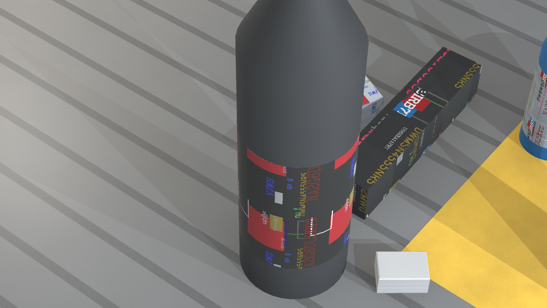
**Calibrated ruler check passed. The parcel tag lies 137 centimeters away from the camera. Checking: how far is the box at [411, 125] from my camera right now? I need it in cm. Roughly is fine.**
92 centimeters

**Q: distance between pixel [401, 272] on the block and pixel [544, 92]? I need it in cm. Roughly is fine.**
20 centimeters

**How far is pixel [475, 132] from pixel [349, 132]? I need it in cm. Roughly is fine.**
28 centimeters

